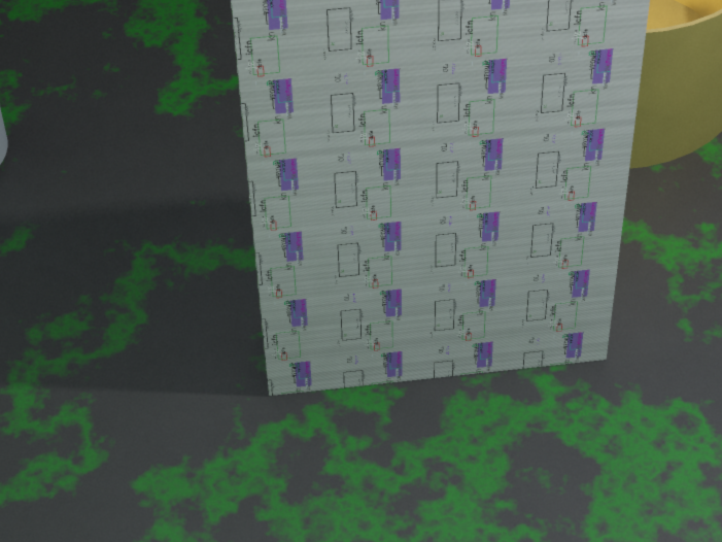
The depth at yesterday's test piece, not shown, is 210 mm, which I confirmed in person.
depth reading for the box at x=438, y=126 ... 865 mm
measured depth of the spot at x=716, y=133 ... 1141 mm
